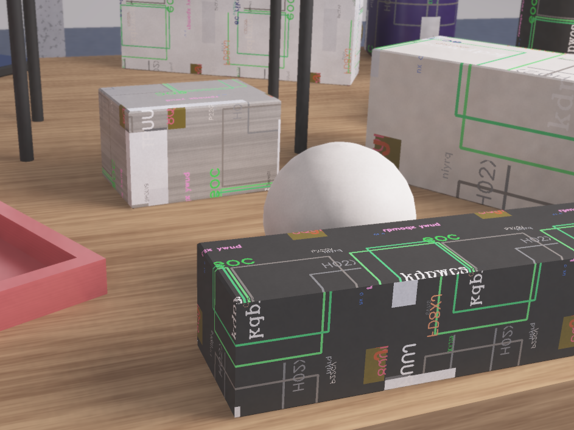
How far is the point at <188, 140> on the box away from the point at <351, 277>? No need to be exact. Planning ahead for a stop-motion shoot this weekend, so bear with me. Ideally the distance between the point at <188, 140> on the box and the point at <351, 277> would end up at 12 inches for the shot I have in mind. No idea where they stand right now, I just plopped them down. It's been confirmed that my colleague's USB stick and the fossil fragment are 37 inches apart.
Roughly 7 inches in a straight line.
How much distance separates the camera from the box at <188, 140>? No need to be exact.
Maybe 15 inches.
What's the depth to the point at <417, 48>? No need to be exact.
It's 17 inches away.
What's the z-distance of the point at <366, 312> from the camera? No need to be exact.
9 inches, roughly.
